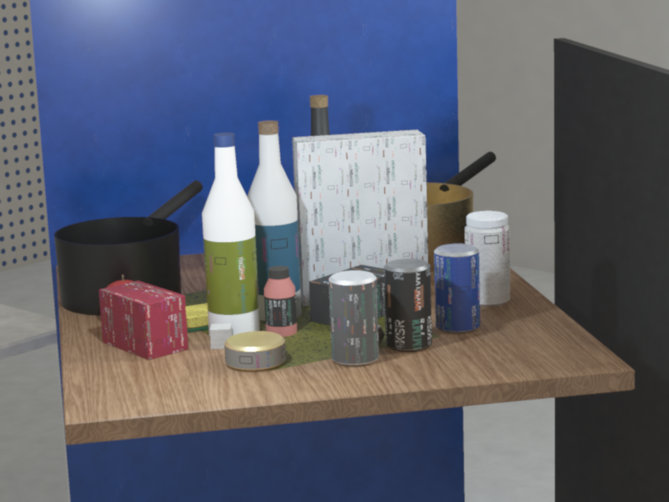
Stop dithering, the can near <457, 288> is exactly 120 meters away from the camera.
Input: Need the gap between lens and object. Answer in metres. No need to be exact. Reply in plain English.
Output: About 2.3 meters, going by the photo. Is 120 meters a typo?
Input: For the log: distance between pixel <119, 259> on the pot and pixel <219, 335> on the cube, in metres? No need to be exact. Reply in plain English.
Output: About 0.3 meters apart.
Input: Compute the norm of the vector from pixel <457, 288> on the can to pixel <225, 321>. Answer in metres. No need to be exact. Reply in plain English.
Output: Roughly 0.3 meters in a straight line.
